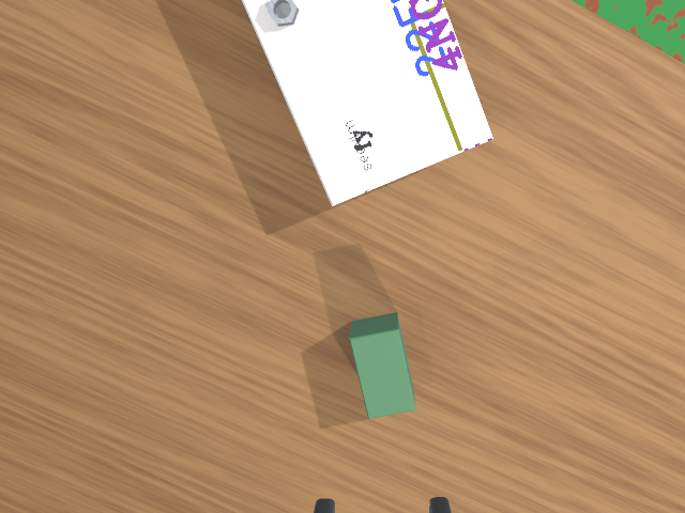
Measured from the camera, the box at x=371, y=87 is 213 mm away.
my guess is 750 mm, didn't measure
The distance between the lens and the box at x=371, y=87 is 213 mm.
